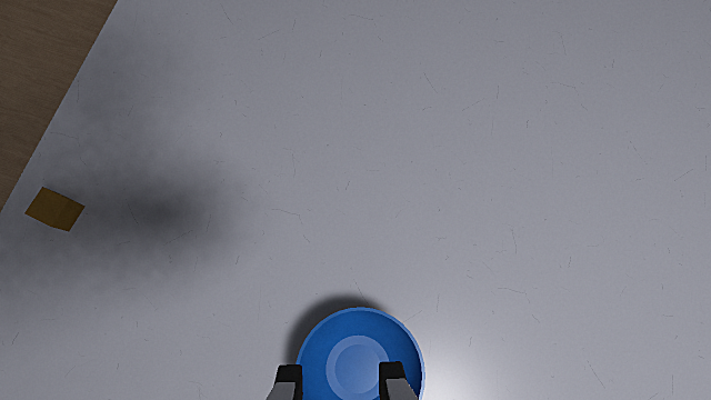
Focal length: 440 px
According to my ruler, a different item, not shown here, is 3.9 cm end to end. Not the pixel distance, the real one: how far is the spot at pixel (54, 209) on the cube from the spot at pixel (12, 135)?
110.4 cm
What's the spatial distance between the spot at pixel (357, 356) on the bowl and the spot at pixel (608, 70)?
44.3 cm
